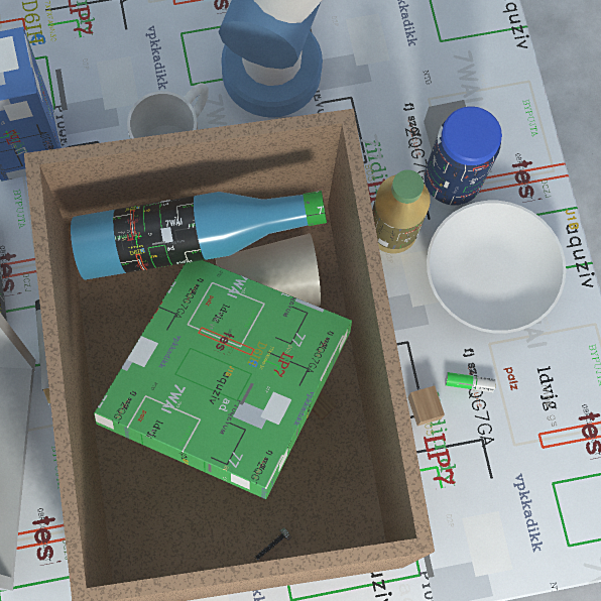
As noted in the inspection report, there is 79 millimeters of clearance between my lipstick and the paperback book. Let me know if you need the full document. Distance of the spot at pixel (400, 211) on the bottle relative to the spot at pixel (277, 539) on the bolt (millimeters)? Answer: 347mm
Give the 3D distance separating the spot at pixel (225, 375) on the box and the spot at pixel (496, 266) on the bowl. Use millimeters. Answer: 367mm
